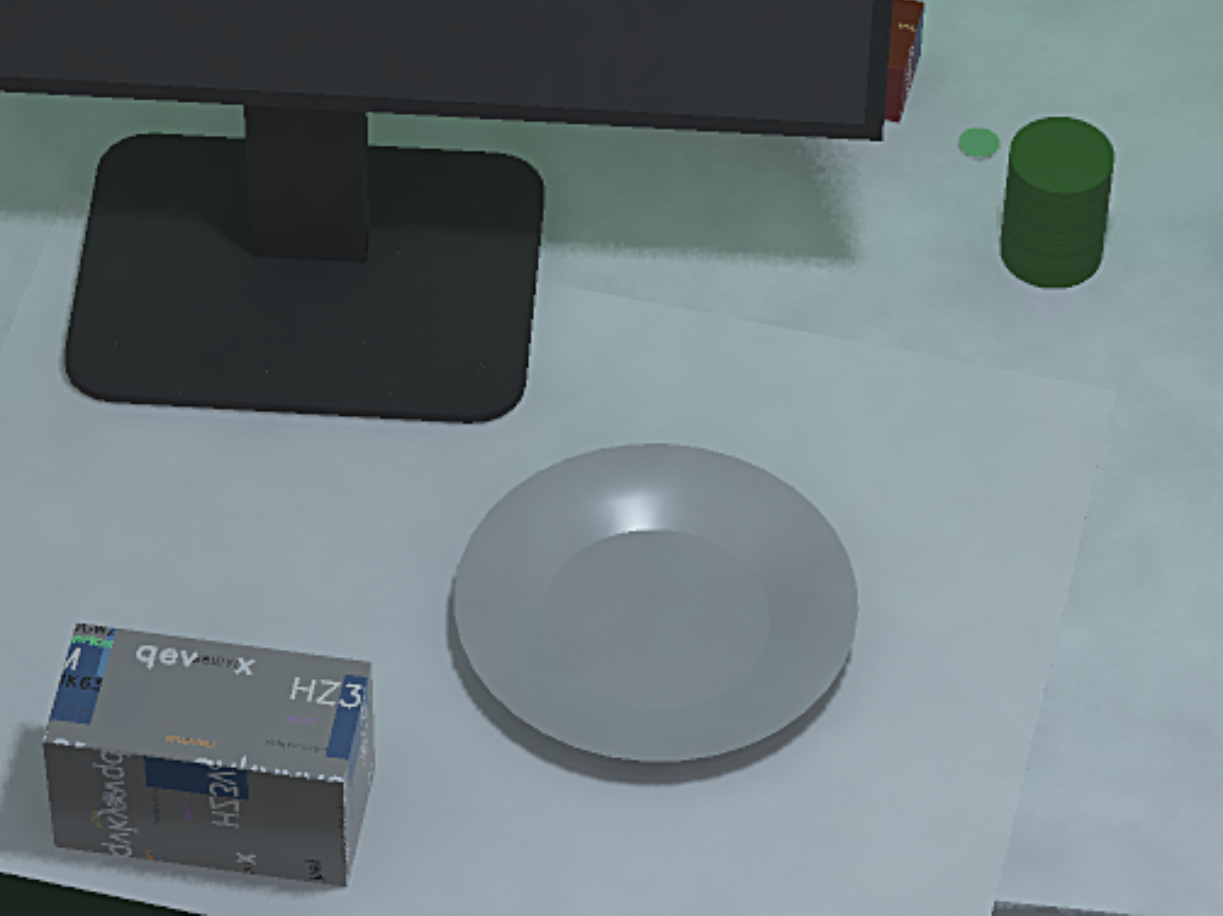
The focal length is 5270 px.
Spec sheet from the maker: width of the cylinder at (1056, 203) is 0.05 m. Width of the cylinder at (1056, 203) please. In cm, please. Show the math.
Physical span ≈ 5.0 cm (your figure)
No estimate is needed, so the answer is 5.0 cm.
